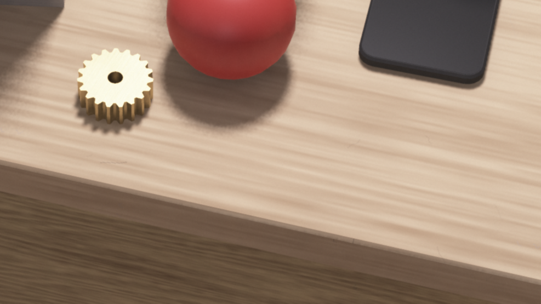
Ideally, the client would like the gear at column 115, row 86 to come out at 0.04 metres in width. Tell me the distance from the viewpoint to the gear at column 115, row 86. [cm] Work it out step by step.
True size ≈ 4.3 cm
Edges: (78, 86), (153, 86)
Apparent size = 153 - 78 = 75 px
Focal length ≈ 2310 px
Depth = focal length · true size / apparent size = 2310 · 4.3 / 75 = 132.4 cm
